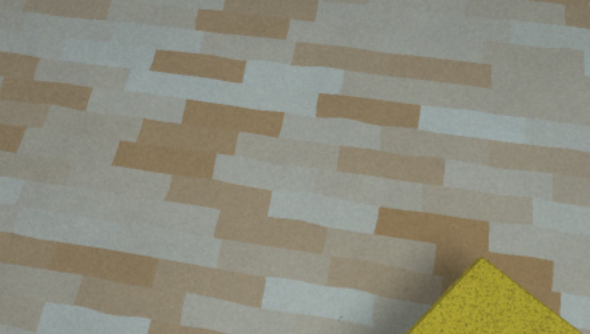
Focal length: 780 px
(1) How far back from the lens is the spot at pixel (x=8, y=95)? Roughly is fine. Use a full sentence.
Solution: The distance between the lens and the spot at pixel (x=8, y=95) is 53 cm.
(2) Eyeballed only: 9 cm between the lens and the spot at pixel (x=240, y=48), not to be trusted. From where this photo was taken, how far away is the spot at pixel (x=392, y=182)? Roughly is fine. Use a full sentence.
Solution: The distance between the lens and the spot at pixel (x=392, y=182) is 50 cm.
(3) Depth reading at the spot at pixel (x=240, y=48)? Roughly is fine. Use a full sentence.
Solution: Measured from the camera, the spot at pixel (x=240, y=48) is 55 cm away.
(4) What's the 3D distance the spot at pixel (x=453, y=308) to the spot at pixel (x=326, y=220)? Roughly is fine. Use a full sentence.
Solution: Measured in 3D, the distance from the spot at pixel (x=453, y=308) to the spot at pixel (x=326, y=220) is 10 cm.
